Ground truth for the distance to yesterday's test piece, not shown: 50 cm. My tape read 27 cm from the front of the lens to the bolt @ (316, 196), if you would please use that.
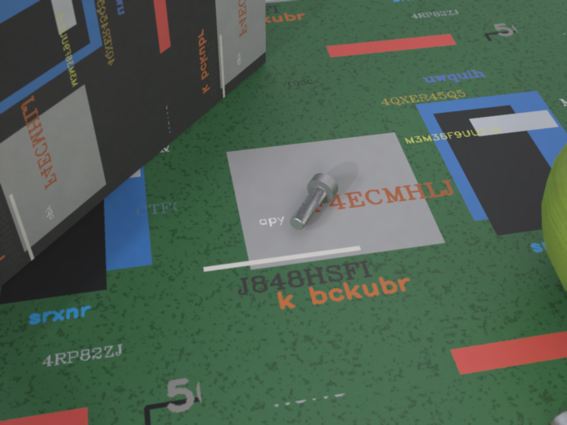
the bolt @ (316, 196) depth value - 27 cm
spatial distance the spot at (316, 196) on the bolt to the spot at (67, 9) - 10.4 cm
